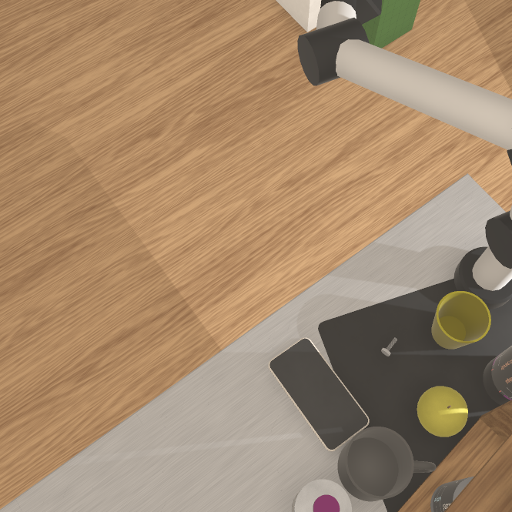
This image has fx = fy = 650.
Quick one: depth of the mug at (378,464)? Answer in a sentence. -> The mug at (378,464) sits 35.5 inches from the camera.
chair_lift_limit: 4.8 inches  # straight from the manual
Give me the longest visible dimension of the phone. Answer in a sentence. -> Along its longest axis, the phone measures 6.1 inches.
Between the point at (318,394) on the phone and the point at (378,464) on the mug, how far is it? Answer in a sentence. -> A straight line from the point at (378,464) on the mug to the point at (318,394) on the phone would be 4.9 inches long.
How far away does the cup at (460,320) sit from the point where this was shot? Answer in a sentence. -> The camera depth at the cup at (460,320) is 38.8 inches.
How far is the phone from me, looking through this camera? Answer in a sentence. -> The distance from the camera to the phone is 36.9 inches.
